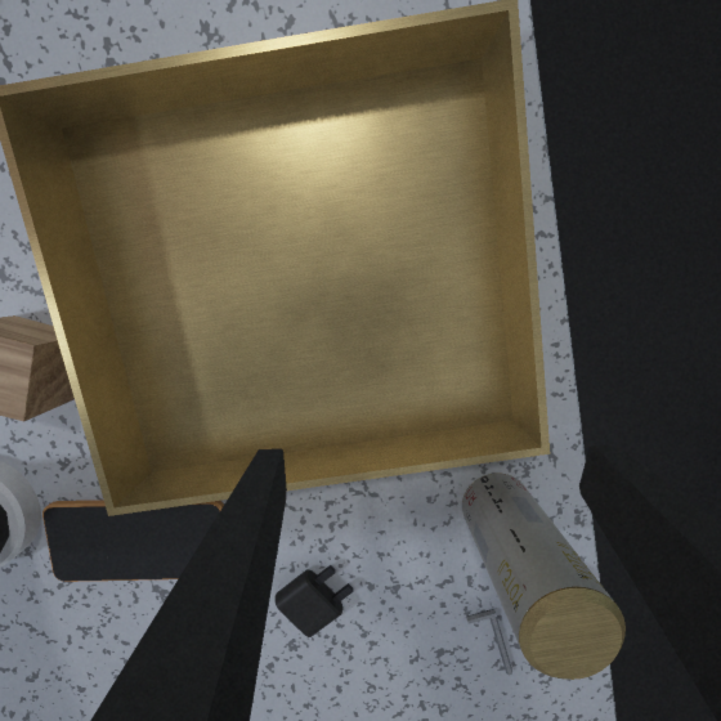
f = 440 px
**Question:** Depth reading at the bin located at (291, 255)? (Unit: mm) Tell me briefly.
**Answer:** The camera sees the bin located at (291, 255) at a depth of 307 mm.

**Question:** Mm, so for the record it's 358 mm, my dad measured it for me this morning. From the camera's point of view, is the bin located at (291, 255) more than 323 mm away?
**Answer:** Yes.

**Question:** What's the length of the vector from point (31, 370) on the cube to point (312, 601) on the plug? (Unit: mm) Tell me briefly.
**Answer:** The distance from point (31, 370) on the cube to point (312, 601) on the plug is 301 mm.

